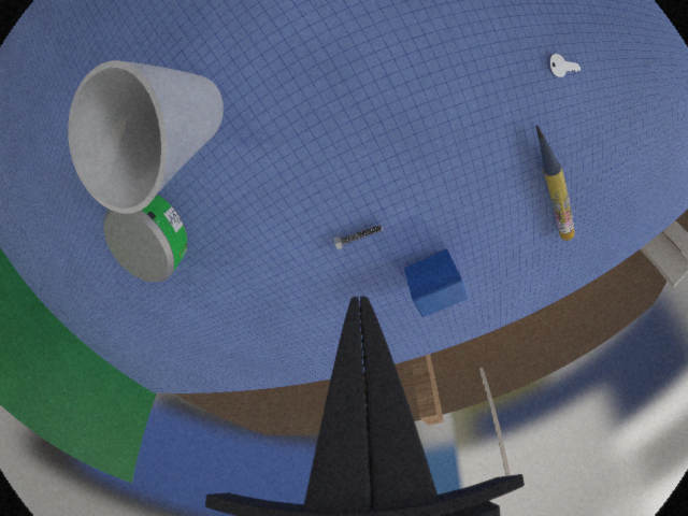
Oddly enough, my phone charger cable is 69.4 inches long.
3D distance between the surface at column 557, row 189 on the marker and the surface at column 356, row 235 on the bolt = 6.9 inches
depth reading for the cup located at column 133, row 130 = 4.2 inches
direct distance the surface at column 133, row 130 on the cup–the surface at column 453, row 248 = 10.3 inches
